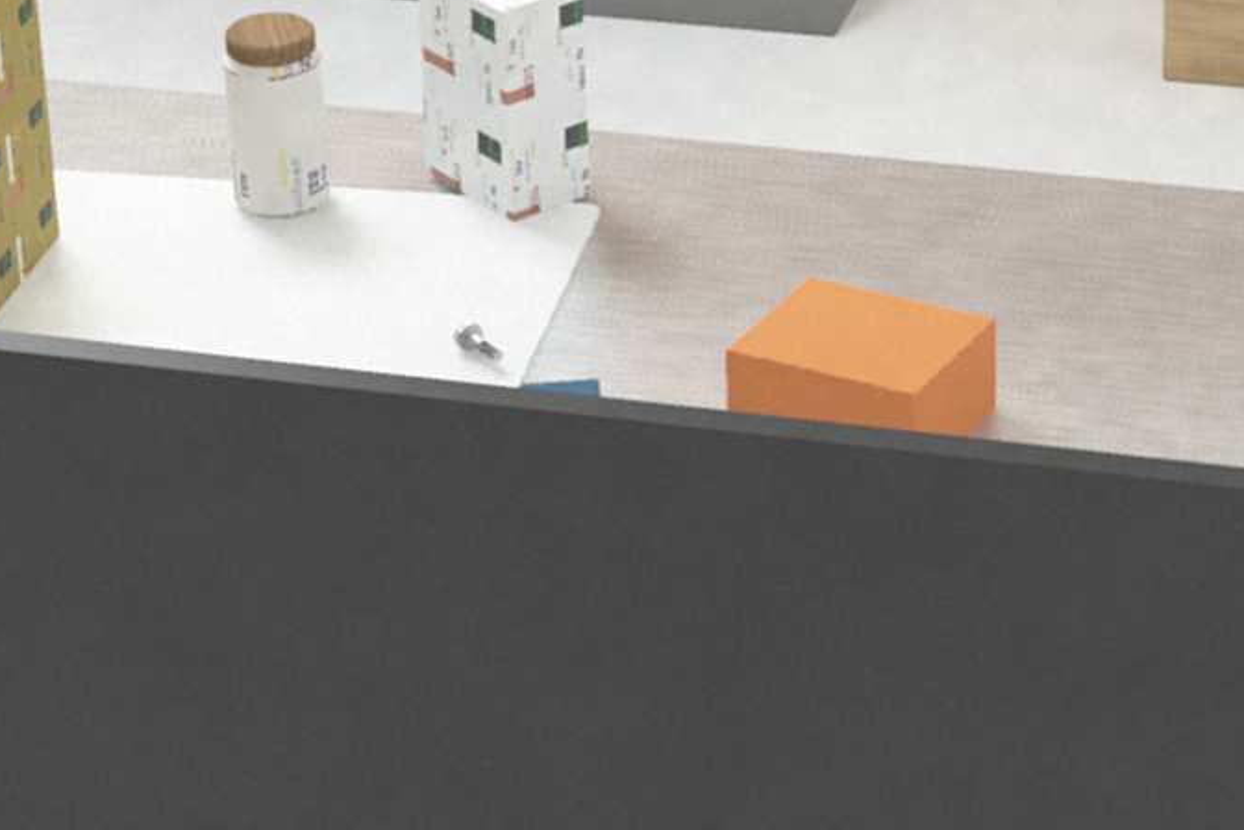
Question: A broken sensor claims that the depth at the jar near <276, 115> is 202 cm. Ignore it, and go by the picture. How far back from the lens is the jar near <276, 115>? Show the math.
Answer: Actual size: about 6.2 cm
Endpoints: (229, 118), (323, 111)
Size in pixels = sqrt((323 - 229)^2 + (118 - 111)^2) = 94 px
Focal length: about 4990 px
Distance from the camera = focal length * actual size / size in pixels = 4990 * 6.2 / 94 = 329.1 cm
